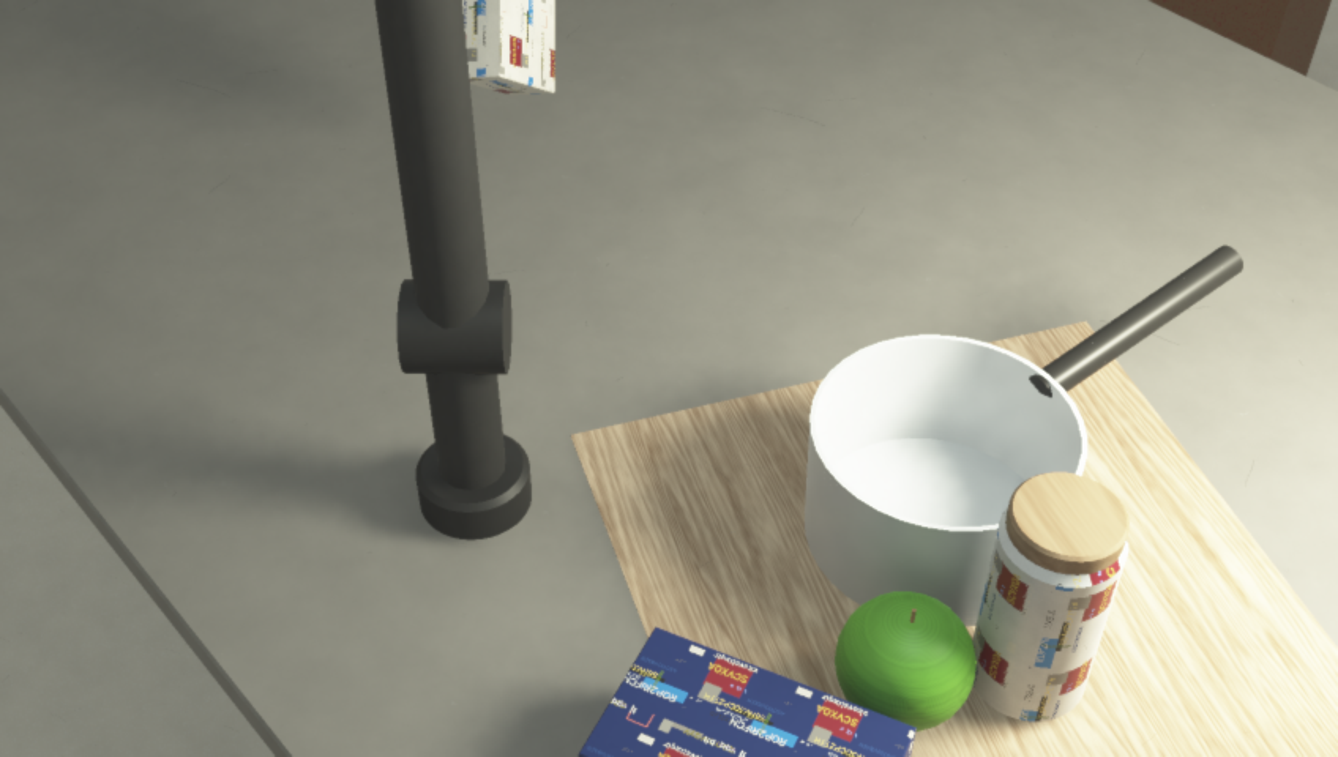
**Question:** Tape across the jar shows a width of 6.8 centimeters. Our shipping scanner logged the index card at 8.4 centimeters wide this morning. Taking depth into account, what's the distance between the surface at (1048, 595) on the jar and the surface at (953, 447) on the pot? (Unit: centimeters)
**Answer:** The Euclidean distance from the surface at (1048, 595) on the jar to the surface at (953, 447) on the pot measures 25.1 centimeters.

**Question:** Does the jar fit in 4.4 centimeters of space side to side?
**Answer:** No.

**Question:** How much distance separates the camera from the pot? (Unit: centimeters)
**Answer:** Relative to the camera, the pot sits at a depth of 108.3 centimeters.

